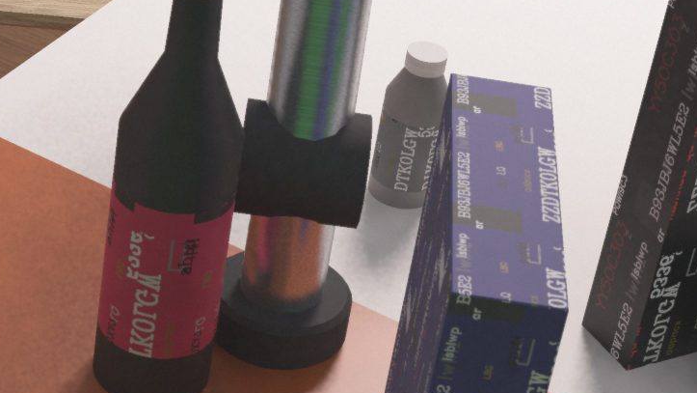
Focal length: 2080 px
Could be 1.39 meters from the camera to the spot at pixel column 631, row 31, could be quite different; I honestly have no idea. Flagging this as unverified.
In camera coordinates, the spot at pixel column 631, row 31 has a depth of 1.84 meters.
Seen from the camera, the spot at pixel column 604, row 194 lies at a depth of 1.61 meters.
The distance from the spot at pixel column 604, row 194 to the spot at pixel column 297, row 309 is 0.35 meters.
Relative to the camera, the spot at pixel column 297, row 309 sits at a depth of 1.37 meters.
